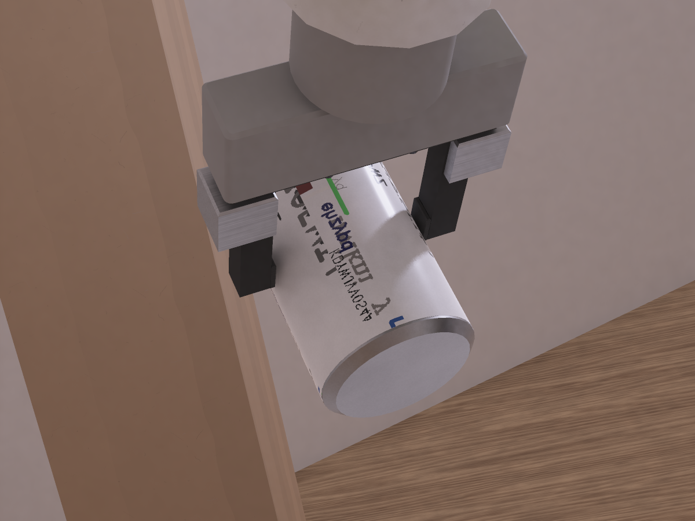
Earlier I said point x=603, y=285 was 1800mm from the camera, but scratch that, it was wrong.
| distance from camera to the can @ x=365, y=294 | 514mm |
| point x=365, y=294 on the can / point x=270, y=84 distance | 97mm |
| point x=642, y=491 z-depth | 2638mm |
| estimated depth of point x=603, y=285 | 3429mm |
